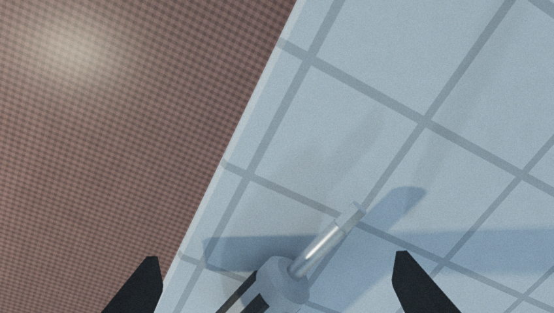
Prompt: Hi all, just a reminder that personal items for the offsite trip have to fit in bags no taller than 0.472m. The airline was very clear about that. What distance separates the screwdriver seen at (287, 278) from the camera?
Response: Looks like 0.108m.

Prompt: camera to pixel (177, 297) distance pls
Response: About 0.131m from the camera.

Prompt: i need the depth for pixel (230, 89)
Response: Its depth is about 0.865m.

